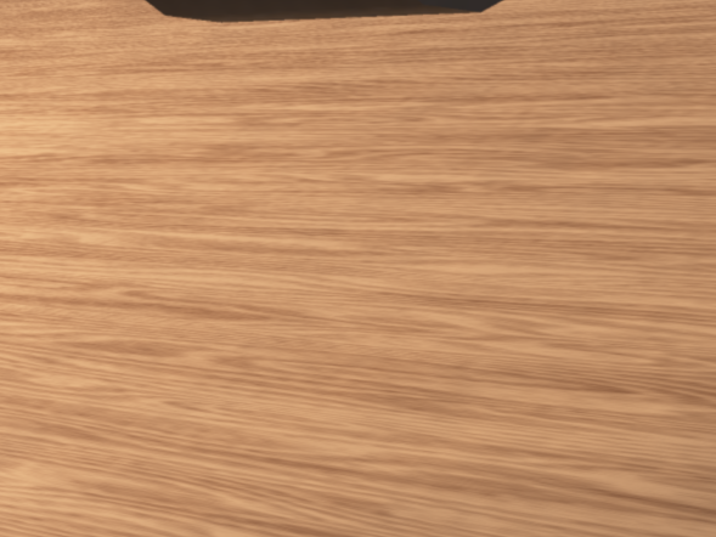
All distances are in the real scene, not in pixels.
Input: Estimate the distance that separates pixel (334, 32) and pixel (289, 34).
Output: roughly 0.046 m
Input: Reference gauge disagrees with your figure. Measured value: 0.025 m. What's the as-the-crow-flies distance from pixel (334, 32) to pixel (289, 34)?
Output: 0.025 m
